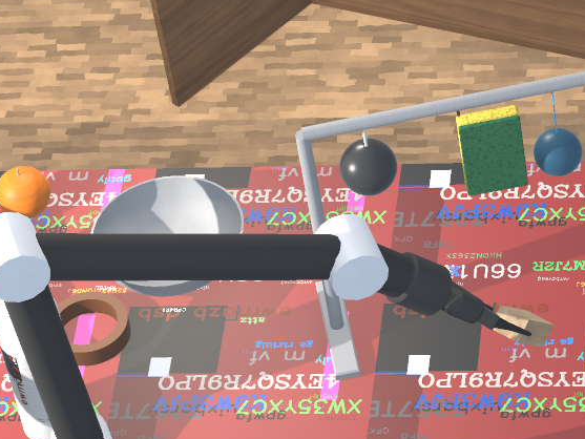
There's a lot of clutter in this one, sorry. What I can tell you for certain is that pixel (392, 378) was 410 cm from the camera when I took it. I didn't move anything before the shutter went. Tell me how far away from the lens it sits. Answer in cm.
410 centimeters.
